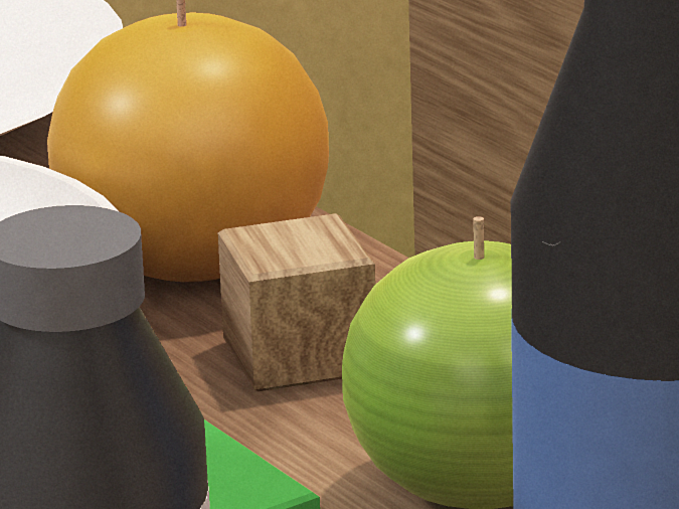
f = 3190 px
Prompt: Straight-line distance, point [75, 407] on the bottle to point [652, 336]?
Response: 0.109 m.

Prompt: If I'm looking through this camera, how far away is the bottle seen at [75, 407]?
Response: 0.599 m.

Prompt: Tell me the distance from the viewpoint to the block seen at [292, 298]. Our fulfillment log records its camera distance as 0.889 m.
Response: 0.889 m.

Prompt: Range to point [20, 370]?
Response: 0.636 m.

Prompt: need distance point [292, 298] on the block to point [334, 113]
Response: 1.309 m.

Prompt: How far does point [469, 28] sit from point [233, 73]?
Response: 0.615 m.

